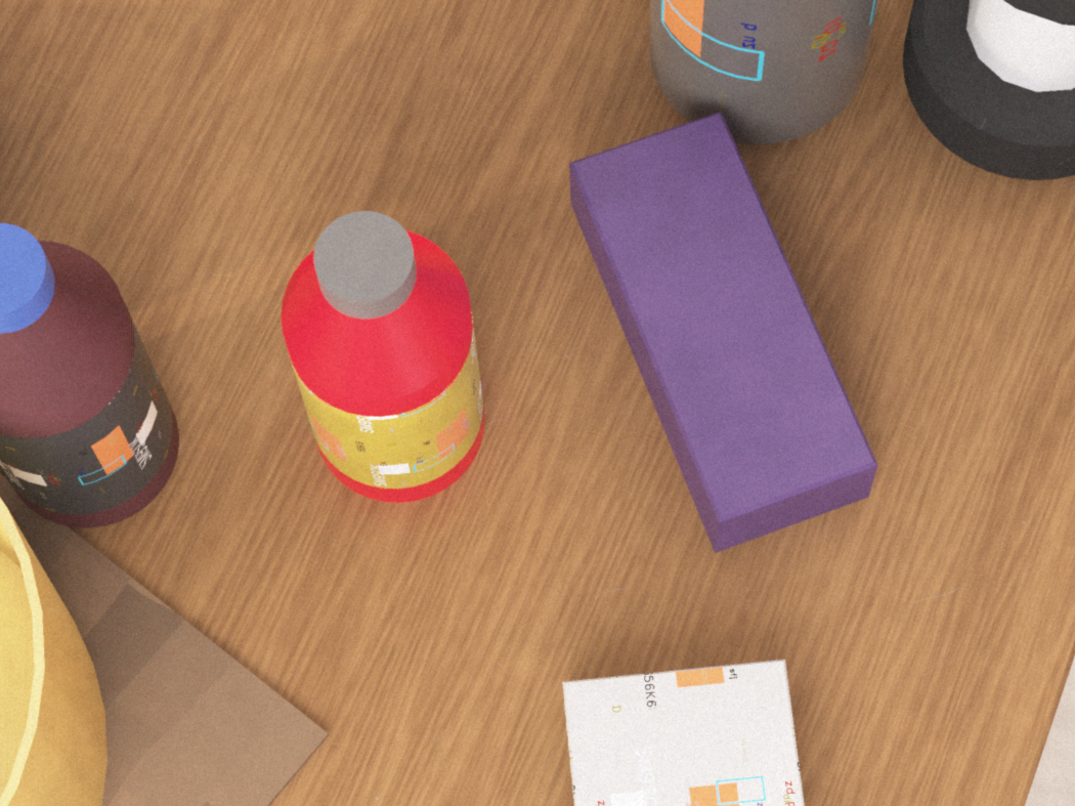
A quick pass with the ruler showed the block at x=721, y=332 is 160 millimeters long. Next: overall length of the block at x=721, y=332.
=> 160 millimeters
